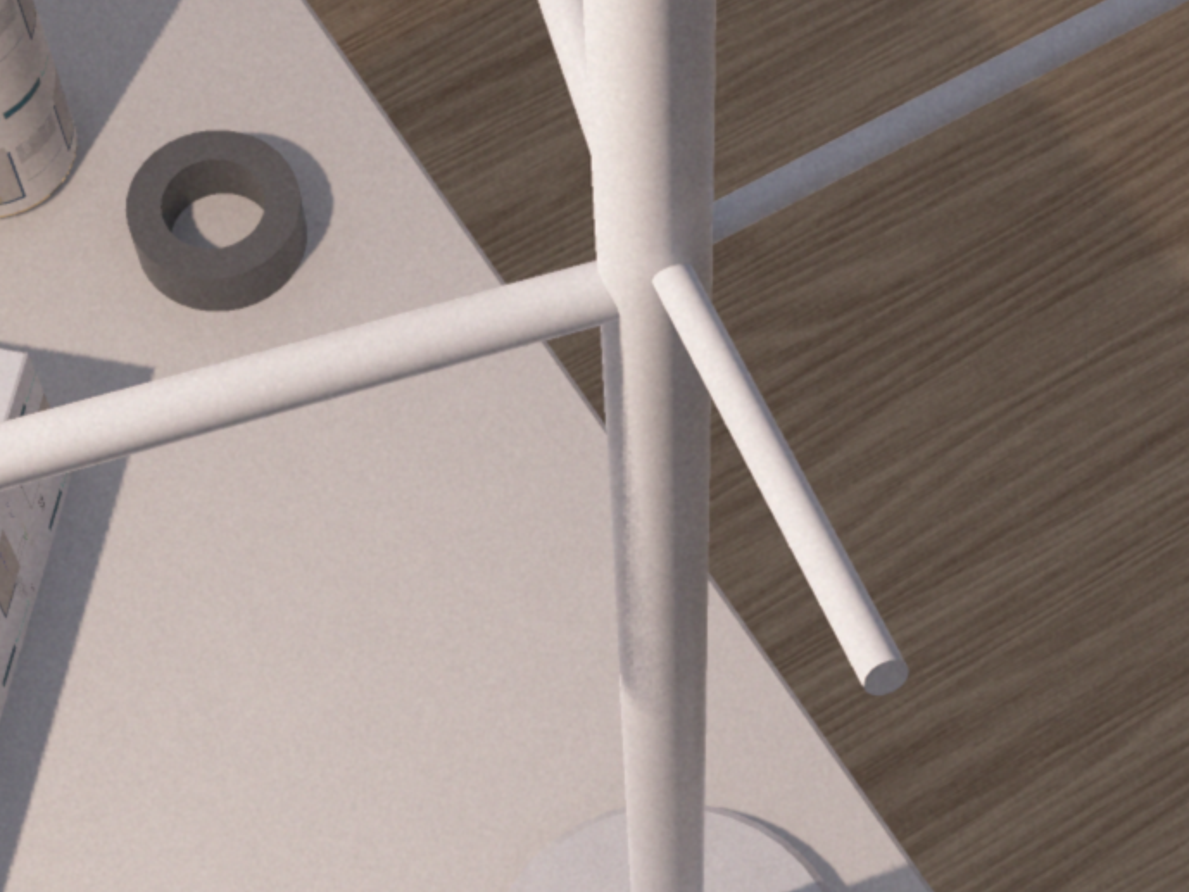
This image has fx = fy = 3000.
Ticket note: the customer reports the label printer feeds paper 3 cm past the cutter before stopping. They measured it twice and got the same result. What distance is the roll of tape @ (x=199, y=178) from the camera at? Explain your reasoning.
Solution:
Actual size ≈ 5.3 cm
Endpoints: (134, 241), (301, 199)
Apparent size = √((301 - 134)² + (241 - 199)²) = 172 px
Depth = focal length · actual size / apparent size = 3000 · 5.3 / 172 = 92.4 cm
